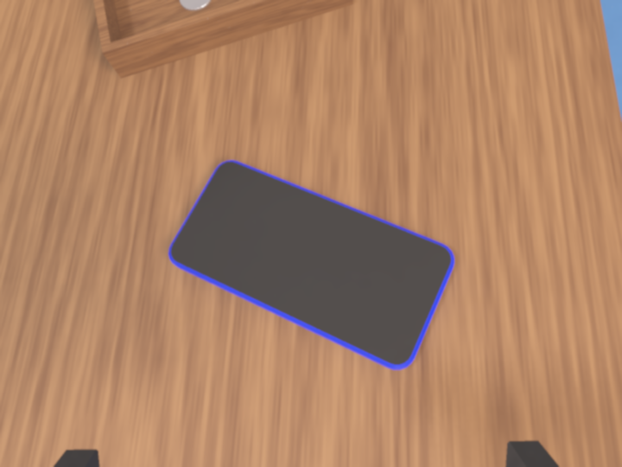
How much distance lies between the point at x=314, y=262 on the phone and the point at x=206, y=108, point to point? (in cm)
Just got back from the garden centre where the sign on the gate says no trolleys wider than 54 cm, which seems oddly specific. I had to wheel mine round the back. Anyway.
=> 14 cm
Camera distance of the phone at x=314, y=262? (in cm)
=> 32.1 cm
